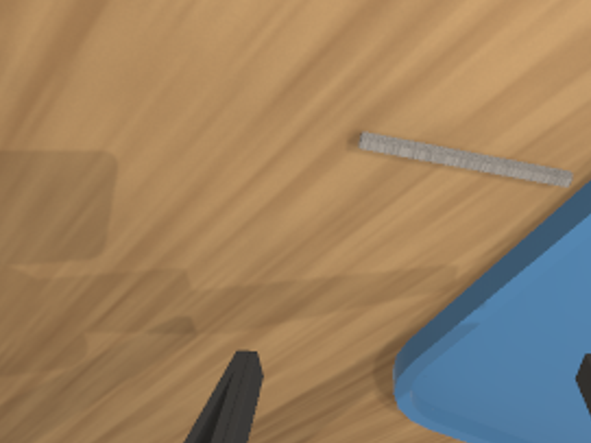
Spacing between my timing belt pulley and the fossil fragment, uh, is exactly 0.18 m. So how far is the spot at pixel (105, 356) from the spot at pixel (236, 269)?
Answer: ~0.082 m
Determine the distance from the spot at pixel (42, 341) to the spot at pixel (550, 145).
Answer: ~0.204 m
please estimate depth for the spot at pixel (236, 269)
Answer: ~0.155 m
